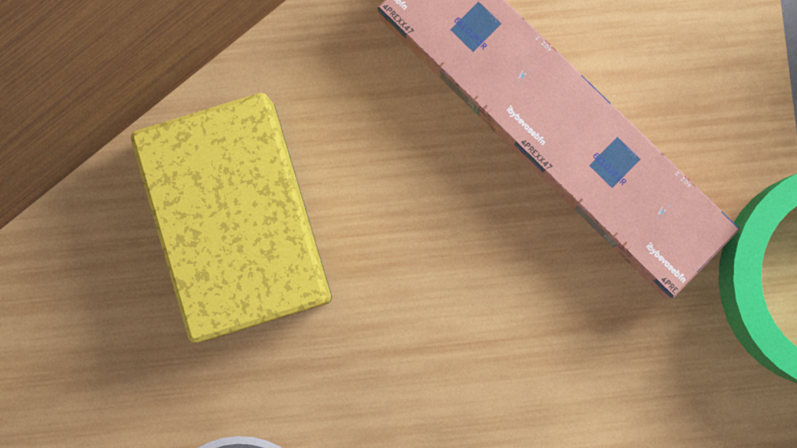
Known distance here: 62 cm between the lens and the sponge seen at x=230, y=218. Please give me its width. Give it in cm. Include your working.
Distance = 62.0 cm, as given
Opposite edges: (159, 238), (301, 196)
Size in pixels = sqrt((301 - 159)^2 + (238 - 196)^2) = 148 px
Focal length ≈ 1900 px
True size = distance * size in pixels / focal length = 62.0 * 148 / 1900 = 4.8 cm
